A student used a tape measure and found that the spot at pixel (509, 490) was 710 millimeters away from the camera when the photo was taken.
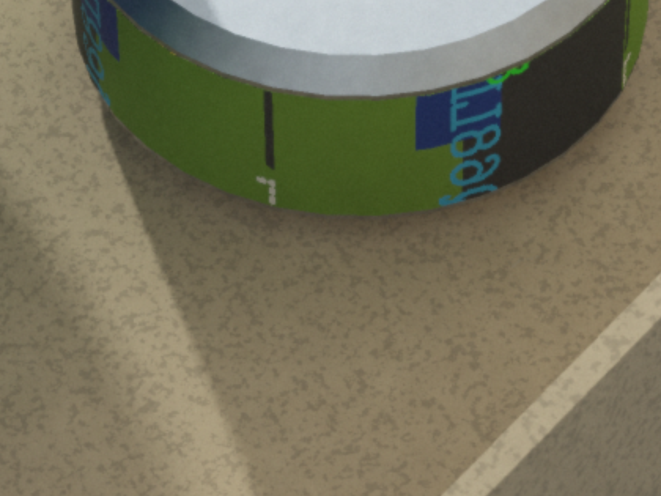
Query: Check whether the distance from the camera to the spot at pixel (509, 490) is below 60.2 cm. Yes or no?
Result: no
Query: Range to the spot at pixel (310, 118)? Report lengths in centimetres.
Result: 82.6 cm
